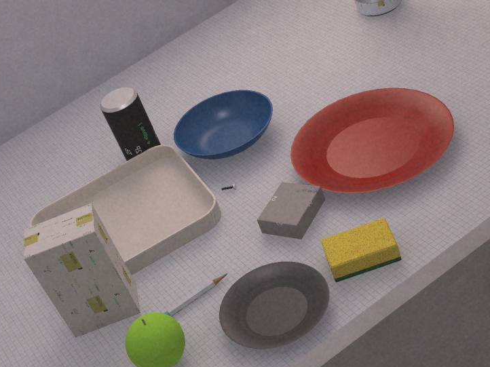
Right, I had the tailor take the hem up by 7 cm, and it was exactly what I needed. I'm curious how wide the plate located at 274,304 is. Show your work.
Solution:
Distance from the camera ≈ 111.9 cm
Edges: (222, 327), (326, 282)
Size in the image = √((326 − 222)² + (327 − 282)²) = 113 px
Focal length ≈ 870 px
Physical size = distance from the camera × size in the image ÷ focal length = 111.9 × 113 ÷ 870 = 14.5 cm
